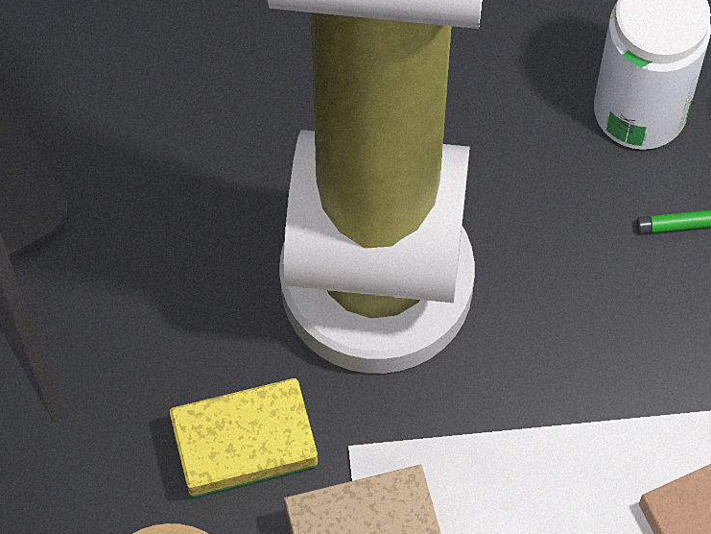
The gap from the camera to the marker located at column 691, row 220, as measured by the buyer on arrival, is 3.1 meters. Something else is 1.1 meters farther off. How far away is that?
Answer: 4.2 meters.
